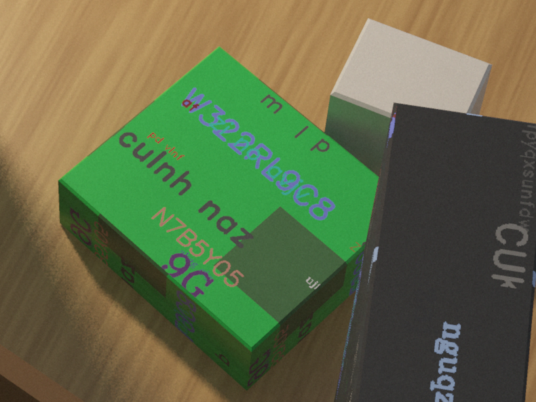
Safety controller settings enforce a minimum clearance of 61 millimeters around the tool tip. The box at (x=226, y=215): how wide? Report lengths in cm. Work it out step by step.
Distance from the camera ~ 67.2 cm
Opposite edges: (130, 120), (337, 306)
Size in the image = sqrt((337 - 130)**2 + (306 - 120)**2) = 278 px
Focal length ~ 2200 px
Physical size = distance from the camera * size in the image / focal length = 67.2 * 278 / 2200 = 8.5 cm
